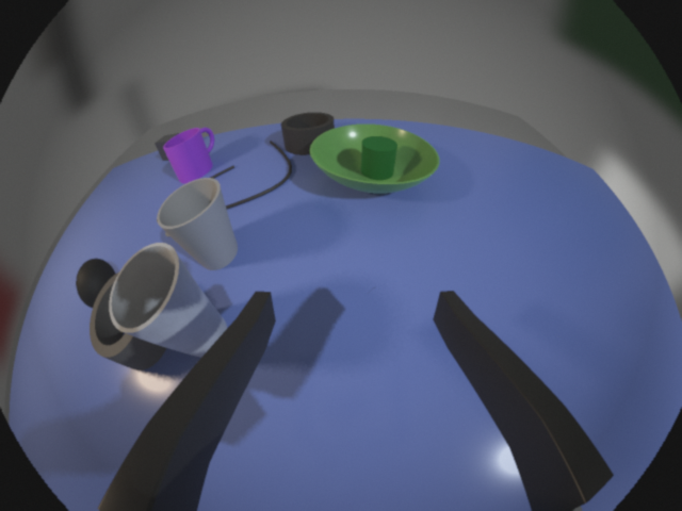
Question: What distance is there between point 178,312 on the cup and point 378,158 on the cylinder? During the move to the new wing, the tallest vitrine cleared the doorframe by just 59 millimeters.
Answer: Roughly 278 millimeters.

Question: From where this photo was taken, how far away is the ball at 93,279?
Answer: Roughly 160 millimeters.

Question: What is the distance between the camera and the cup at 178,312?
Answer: Roughly 116 millimeters.

